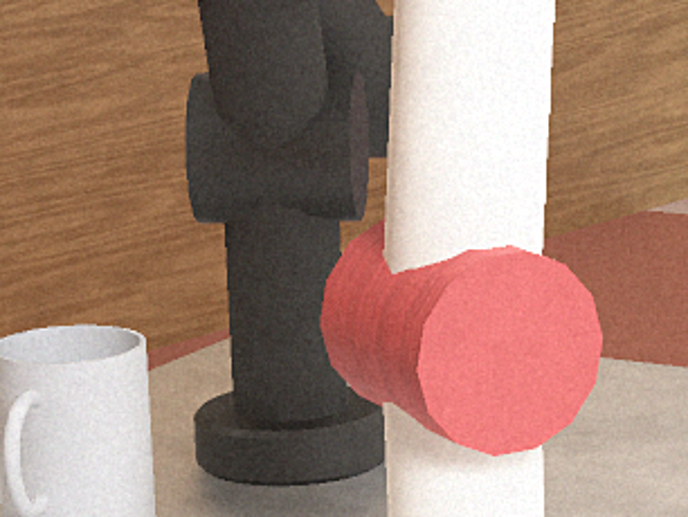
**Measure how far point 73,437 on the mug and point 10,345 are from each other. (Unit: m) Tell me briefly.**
Estimated: 0.09 m.

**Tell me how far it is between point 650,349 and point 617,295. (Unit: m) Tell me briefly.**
Looks like 0.35 m.

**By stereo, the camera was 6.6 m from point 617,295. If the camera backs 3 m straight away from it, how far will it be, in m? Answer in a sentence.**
That comes to 9.6 m.

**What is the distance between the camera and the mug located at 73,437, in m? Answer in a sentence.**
The depth is 2.38 m.

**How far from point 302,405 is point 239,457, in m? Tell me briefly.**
0.05 m

